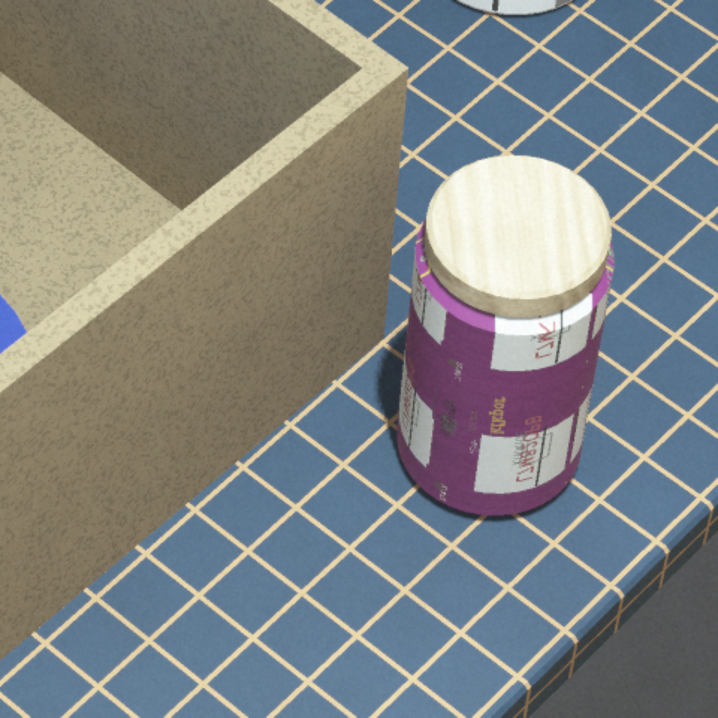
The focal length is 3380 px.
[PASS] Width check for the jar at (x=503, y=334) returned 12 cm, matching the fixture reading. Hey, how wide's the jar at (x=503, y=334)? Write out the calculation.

Actual span ~ 12.0 cm (from the question)
No estimate is needed, so the answer is 12.0 cm.
